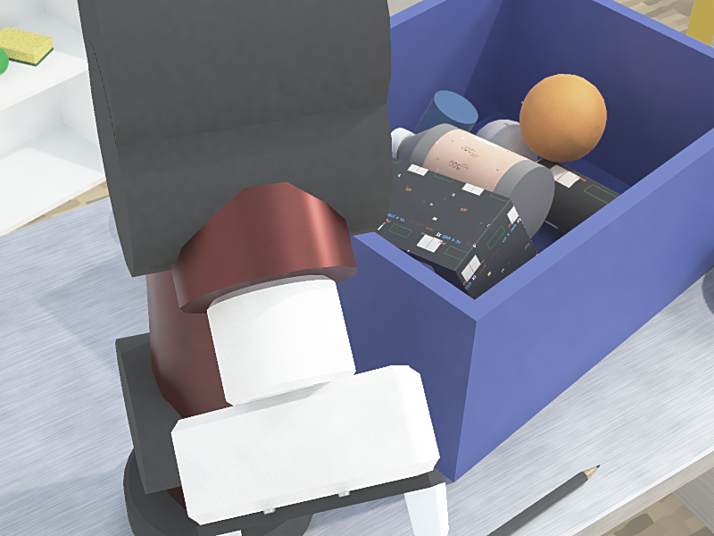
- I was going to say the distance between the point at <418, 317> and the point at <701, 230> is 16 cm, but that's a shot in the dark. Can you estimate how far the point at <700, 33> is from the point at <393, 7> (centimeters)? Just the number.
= 65
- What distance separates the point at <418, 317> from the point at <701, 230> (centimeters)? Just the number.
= 31
